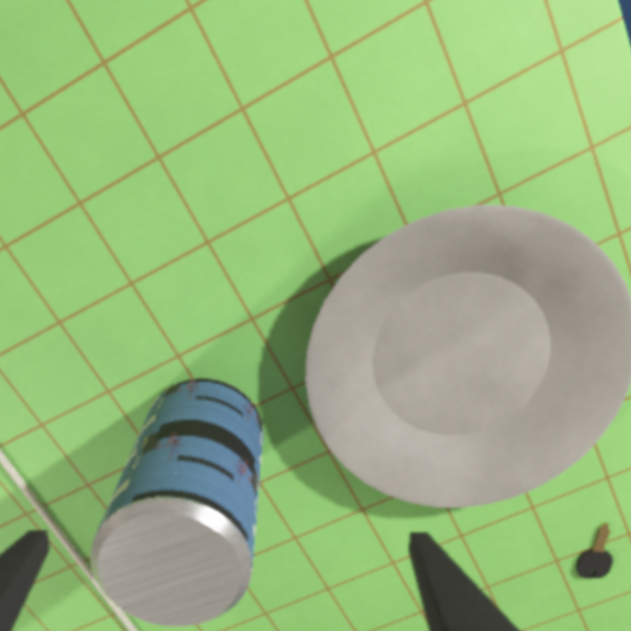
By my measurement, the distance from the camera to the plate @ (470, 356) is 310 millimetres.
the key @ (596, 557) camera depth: 352 millimetres
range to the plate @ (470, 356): 310 millimetres
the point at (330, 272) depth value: 298 millimetres
